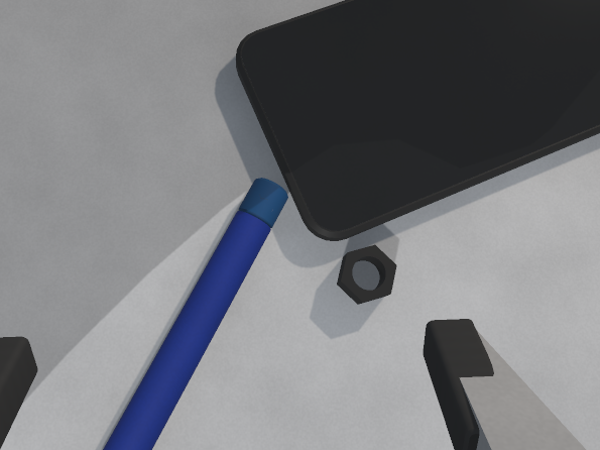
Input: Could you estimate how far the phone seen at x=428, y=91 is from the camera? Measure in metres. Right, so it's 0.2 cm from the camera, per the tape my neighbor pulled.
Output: It looks closer to 0.197 meters, so I'd double-check that 0.2 cm.
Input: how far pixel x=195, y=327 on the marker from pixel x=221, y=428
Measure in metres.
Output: 0.033 meters.
